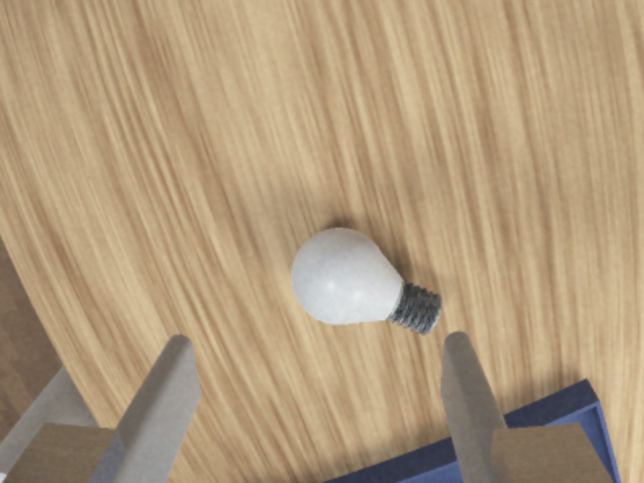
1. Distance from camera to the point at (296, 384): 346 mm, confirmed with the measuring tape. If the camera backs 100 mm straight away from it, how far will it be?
446 mm
